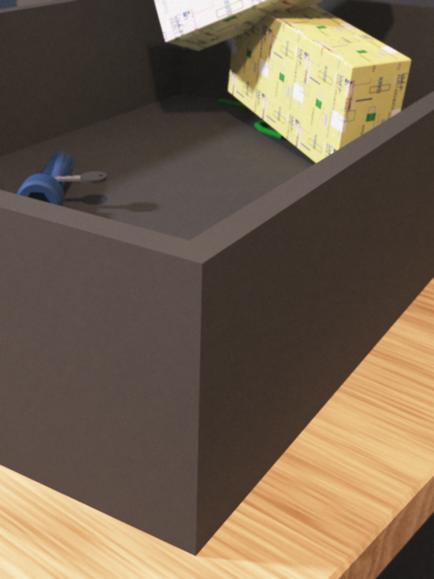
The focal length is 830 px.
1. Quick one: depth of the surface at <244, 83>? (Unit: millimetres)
788 mm
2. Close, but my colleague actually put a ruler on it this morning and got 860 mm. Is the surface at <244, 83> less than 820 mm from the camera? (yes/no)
no
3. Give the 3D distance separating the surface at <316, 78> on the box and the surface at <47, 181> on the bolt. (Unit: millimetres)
267 mm
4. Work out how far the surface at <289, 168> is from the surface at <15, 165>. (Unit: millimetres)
251 mm
